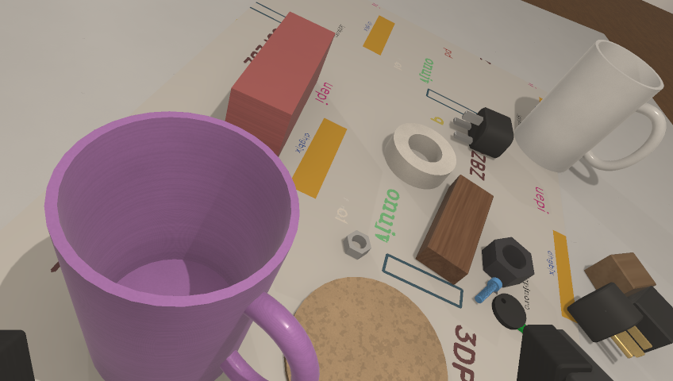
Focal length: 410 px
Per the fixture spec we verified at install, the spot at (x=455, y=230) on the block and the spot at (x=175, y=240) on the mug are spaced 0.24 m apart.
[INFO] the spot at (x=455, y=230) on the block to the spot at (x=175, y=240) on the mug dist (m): 0.24
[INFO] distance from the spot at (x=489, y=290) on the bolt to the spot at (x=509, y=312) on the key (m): 0.026
